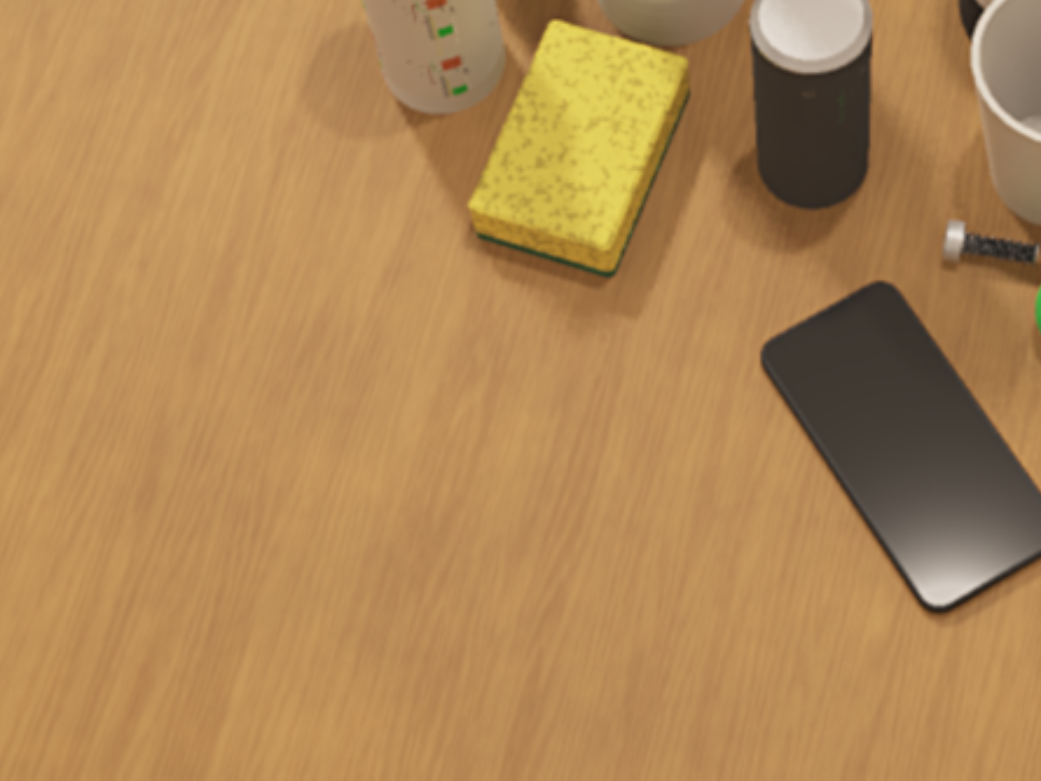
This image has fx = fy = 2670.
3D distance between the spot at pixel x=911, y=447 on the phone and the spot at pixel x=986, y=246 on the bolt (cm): 10.5
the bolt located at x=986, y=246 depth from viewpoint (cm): 122.8
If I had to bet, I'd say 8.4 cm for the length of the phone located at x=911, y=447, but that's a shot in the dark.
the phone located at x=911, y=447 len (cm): 15.1
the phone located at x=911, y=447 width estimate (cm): 7.4
